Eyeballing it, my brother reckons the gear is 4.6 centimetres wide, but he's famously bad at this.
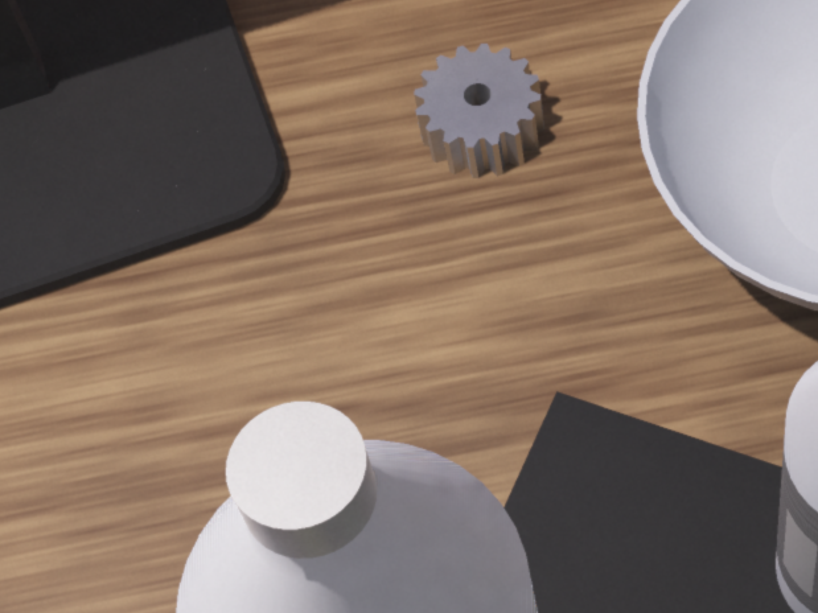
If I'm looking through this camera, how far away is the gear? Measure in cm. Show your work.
Physical span ≈ 5.1 cm
Opposite edges: (417, 118), (541, 103)
Span in the image = sqrt((541 - 417)^2 + (118 - 103)^2) = 125 px
Focal length ≈ 2020 px
Distance = focal length * physical span / span in the image = 2020 * 5.1 / 125 = 82.4 cm
